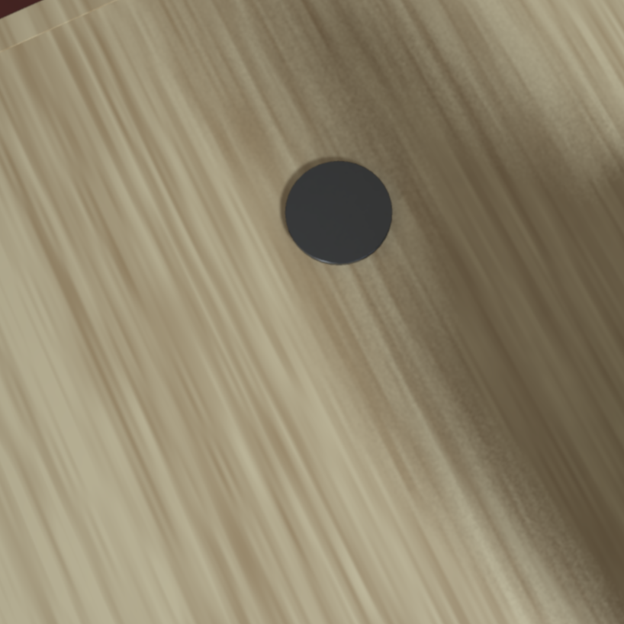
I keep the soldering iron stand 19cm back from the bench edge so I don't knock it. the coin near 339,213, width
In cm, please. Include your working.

Depth ≈ 24.5 cm
Edges: (285, 213), (391, 213)
Span in pixels = 391 − 285 = 106 px
Focal length ≈ 1040 px
True span = depth × span in pixels ÷ focal length = 24.5 × 106 ÷ 1040 = 2.5 cm
